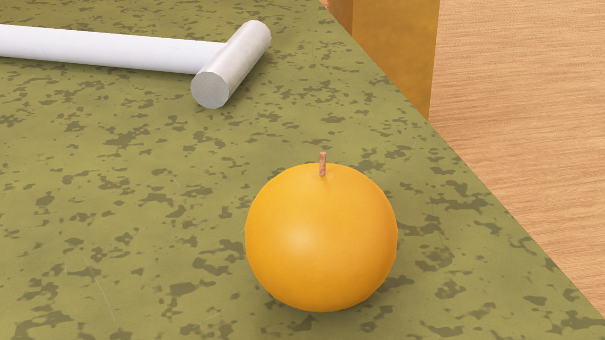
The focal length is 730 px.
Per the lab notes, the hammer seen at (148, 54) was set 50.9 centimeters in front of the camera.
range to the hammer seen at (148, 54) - 50.9 centimeters
